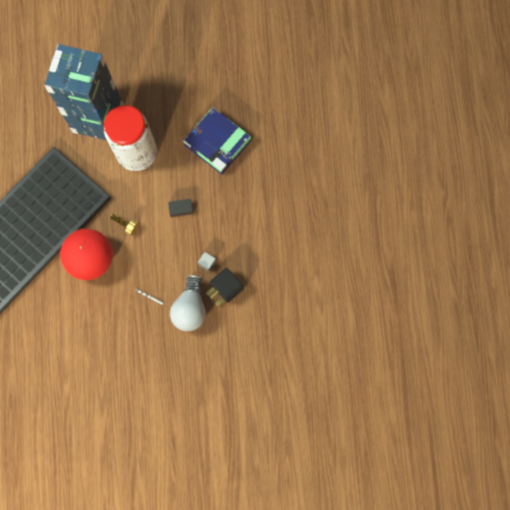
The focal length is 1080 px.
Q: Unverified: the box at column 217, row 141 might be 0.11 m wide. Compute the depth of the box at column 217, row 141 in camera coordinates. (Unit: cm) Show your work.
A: True size: about 8.7 cm
Edge pixels: (197, 124), (237, 157)
Size in the image = sqrt((237 - 197)^2 + (157 - 124)^2) = 52 px
Depth = focal length * true size / size in the image = 1080 * 8.7 / 52 = 180.7 cm
